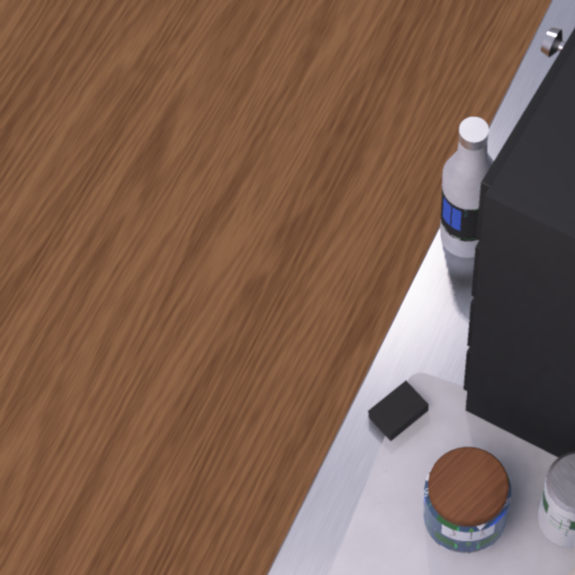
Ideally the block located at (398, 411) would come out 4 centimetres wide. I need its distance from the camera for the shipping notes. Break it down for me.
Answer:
Actual size ~ 5.7 cm
Endpoints: (377, 427), (418, 394)
Size in the image = sqrt((418 - 377)**2 + (427 - 394)**2) = 53 px
Focal length ~ 1710 px
Depth = focal length * actual size / size in the image = 1710 * 5.7 / 53 = 183.9 cm
